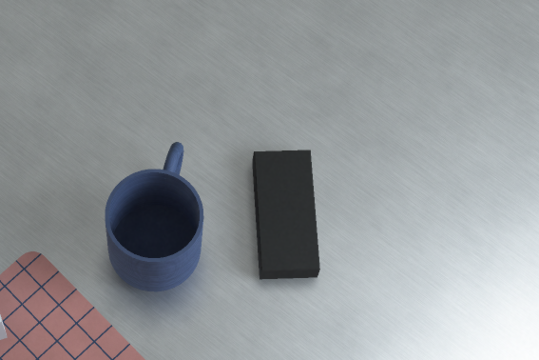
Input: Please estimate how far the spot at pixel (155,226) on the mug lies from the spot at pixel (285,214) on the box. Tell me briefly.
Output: That's roughly 0.106 m.
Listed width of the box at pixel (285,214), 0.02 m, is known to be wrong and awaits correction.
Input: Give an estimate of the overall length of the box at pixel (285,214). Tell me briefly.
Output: 0.104 m end to end.
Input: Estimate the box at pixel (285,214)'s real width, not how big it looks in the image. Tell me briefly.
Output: I'd say 0.047 m.
